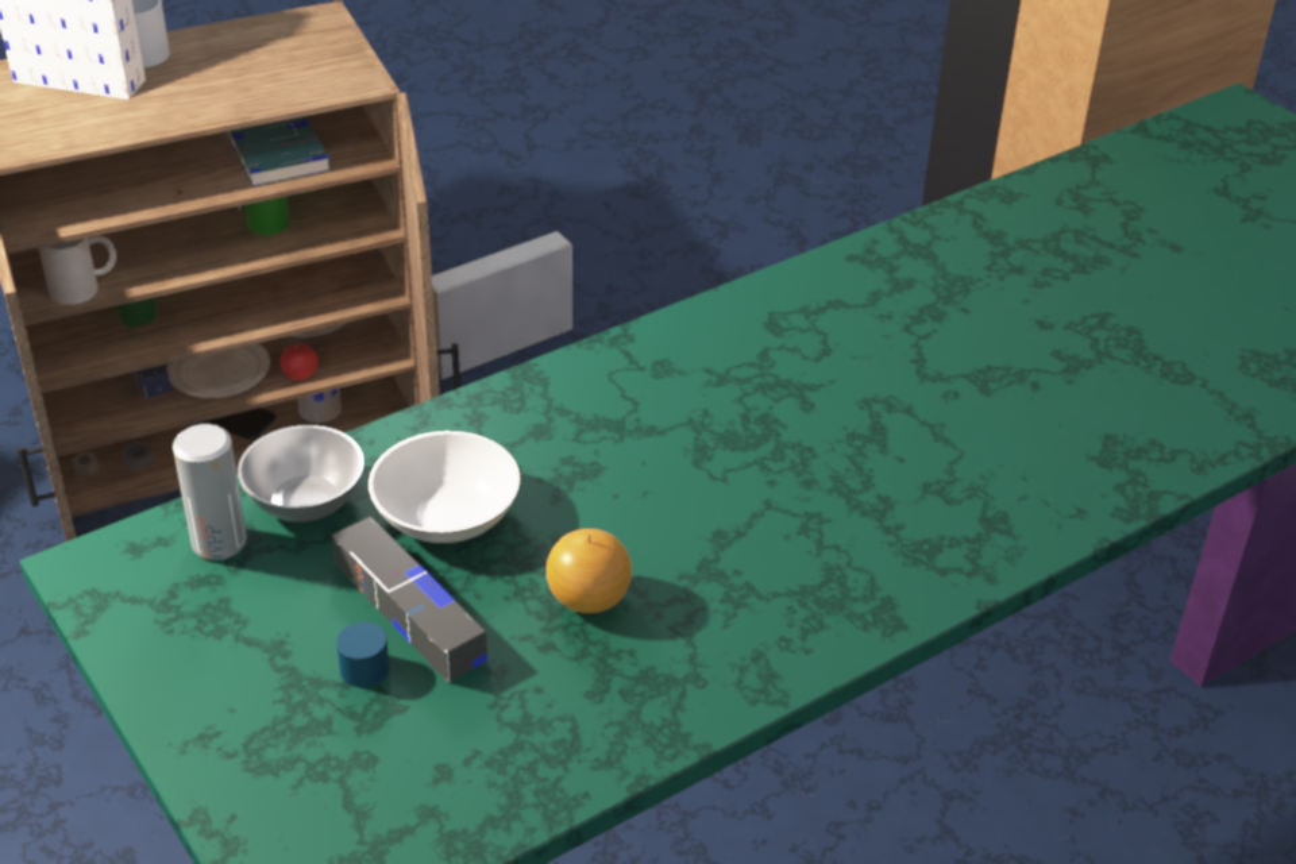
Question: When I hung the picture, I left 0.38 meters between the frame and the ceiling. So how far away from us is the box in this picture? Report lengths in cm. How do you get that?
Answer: Physical span ≈ 5.5 cm
Edges: (388, 618), (431, 577)
Span in pixels = sqrt((431 - 388)^2 + (618 - 577)^2) = 59 px
Focal length ≈ 1860 px
Distance from the camera = focal length * physical span / span in pixels = 1860 * 5.5 / 59 = 173.4 cm
